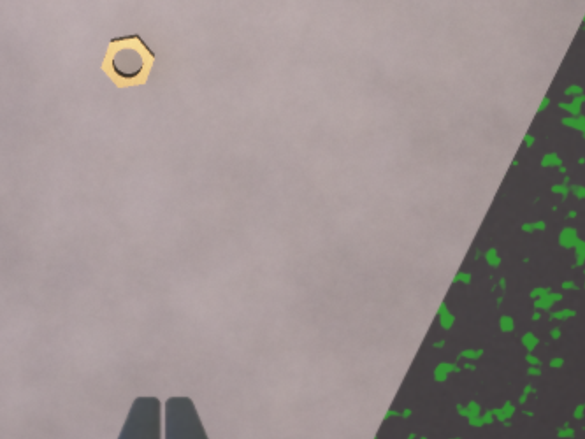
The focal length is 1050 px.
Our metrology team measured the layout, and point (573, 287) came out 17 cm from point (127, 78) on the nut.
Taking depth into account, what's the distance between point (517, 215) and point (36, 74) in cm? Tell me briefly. 16.8 cm
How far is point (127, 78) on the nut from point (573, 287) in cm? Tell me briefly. 17 cm
